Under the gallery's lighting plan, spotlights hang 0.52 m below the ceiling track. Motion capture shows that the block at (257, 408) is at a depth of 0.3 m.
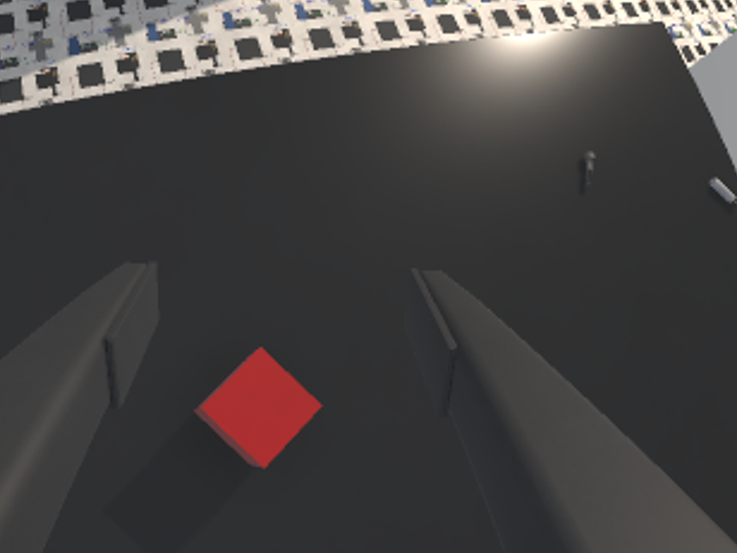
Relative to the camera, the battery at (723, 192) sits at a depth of 0.49 m.
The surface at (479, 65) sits 0.45 m from the camera.
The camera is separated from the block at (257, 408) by 0.3 m.
